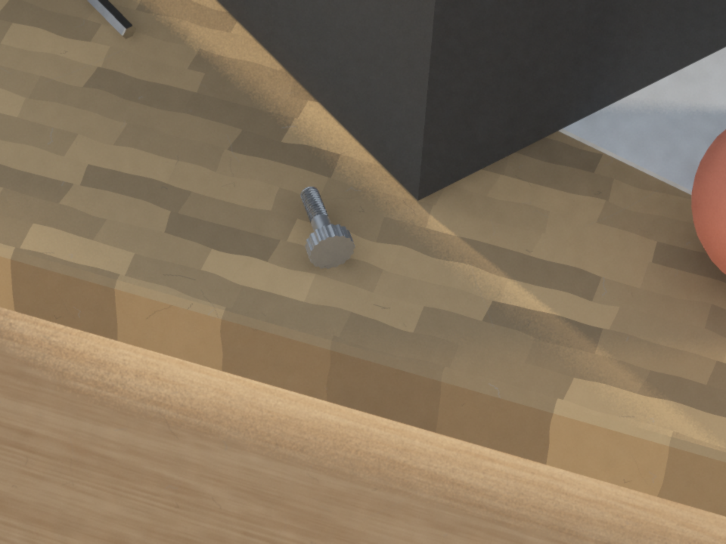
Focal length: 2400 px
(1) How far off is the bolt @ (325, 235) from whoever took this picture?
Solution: Maybe 72cm.
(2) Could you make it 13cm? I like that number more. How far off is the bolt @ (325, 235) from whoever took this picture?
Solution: I'd say 72cm.
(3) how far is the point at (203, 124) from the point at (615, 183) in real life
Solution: About 13.3cm, straight-line.
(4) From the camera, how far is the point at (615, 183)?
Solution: Its depth is about 75.9cm.
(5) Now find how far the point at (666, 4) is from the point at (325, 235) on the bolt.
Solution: Just about 13.7cm.
